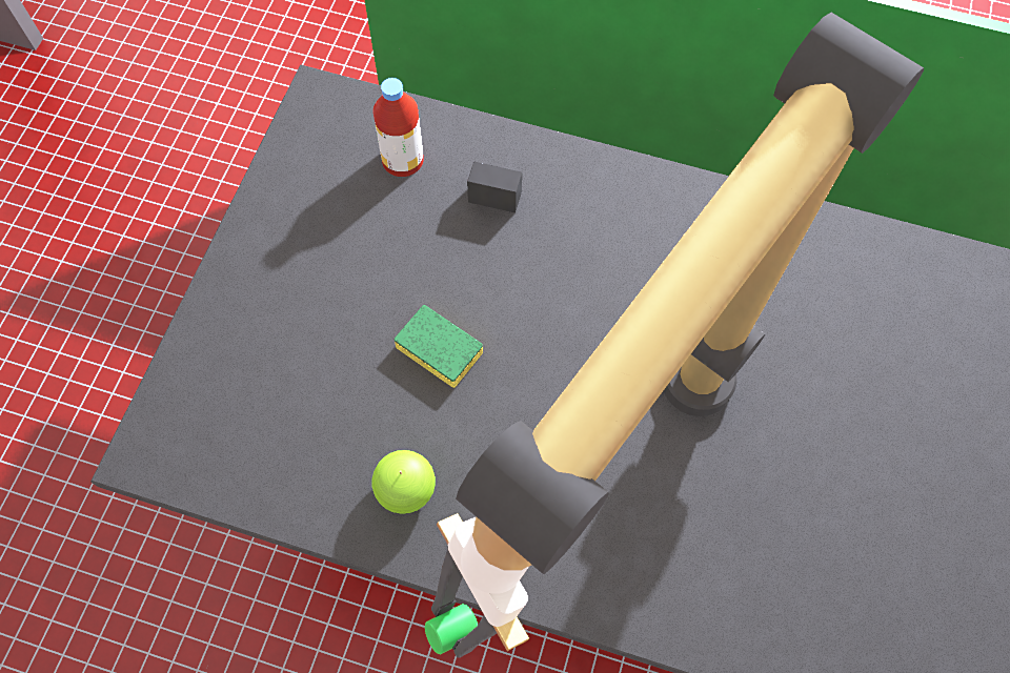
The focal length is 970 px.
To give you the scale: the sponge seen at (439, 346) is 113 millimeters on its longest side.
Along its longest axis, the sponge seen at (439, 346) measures 113 millimeters.
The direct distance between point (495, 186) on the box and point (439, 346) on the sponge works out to 264 millimeters.
